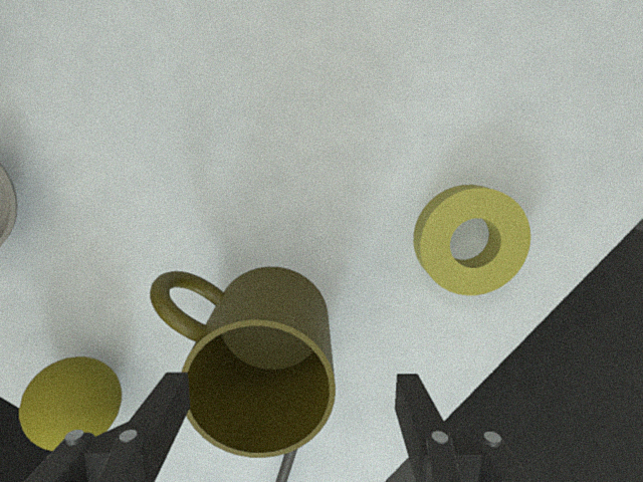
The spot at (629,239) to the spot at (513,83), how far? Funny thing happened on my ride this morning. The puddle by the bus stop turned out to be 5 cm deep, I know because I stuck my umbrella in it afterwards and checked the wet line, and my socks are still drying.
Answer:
65.2 cm.
